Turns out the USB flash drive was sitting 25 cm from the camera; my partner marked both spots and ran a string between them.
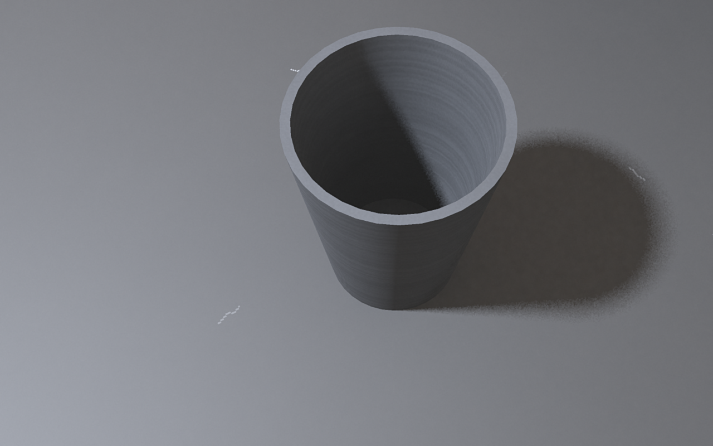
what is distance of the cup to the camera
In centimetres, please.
Approximately 30 cm
